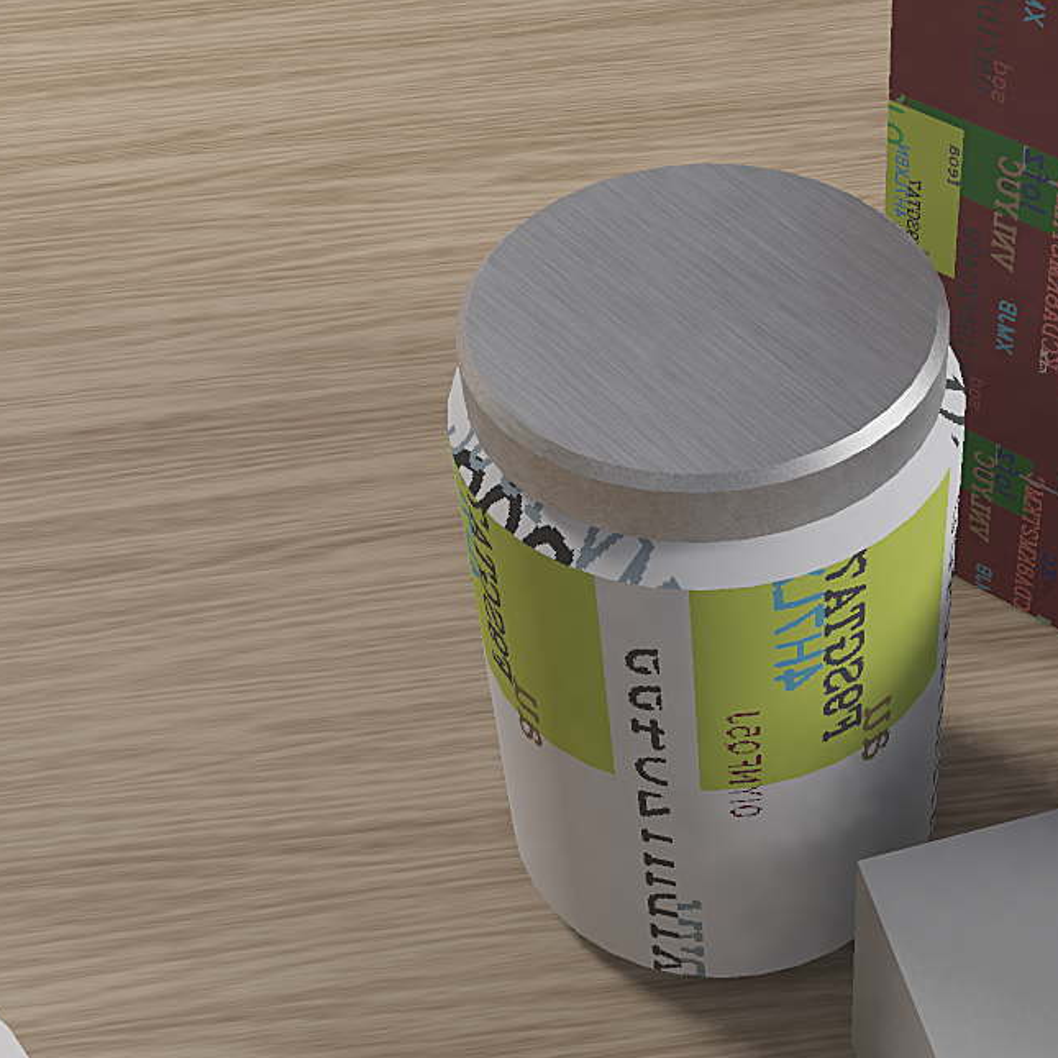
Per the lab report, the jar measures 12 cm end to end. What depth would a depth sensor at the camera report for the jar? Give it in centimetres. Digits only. 26
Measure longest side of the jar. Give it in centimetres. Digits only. 12
